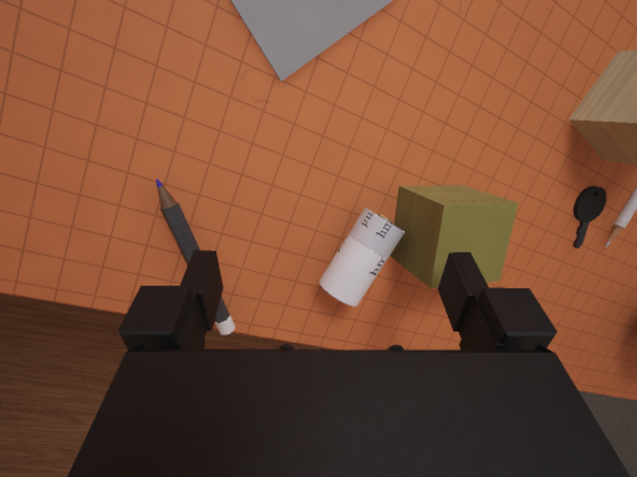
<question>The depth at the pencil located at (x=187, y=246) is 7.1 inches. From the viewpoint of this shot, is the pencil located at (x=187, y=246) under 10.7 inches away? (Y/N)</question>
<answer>Y</answer>
